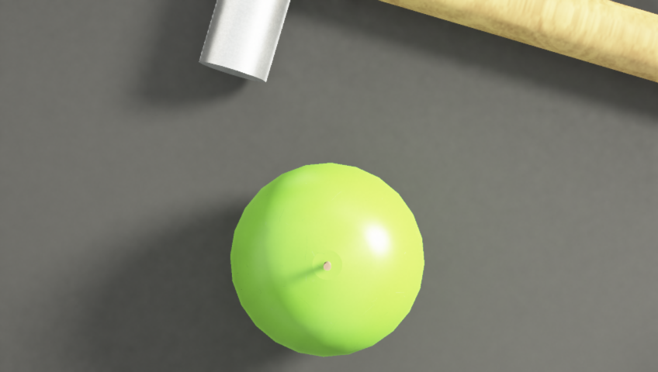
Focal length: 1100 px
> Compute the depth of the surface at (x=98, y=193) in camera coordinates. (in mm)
Close to 435 millimetres.
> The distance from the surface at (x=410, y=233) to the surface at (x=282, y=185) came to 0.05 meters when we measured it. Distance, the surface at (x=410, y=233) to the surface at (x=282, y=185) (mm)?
50 millimetres
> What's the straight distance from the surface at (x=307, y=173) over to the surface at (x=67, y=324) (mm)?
Straight line: 128 millimetres.
